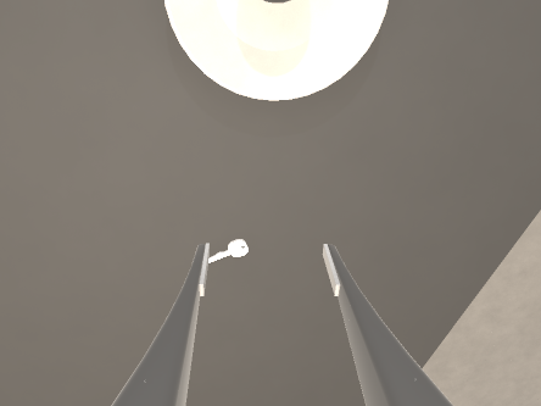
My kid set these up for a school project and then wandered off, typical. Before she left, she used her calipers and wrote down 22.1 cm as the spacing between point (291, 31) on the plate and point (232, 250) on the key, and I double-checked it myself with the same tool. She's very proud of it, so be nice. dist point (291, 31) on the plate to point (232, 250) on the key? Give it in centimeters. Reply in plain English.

That's given as 22.1 centimeters.

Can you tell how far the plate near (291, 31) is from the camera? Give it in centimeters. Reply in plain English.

That's 32.2 centimeters.

